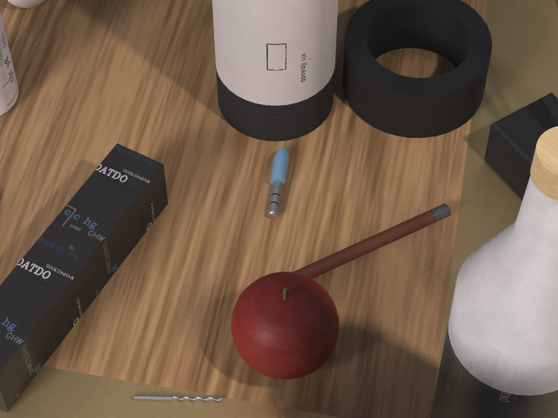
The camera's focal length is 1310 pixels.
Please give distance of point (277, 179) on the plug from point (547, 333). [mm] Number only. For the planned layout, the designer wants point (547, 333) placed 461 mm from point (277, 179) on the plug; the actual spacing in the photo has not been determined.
338
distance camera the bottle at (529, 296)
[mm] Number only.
630
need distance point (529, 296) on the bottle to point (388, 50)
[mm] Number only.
430
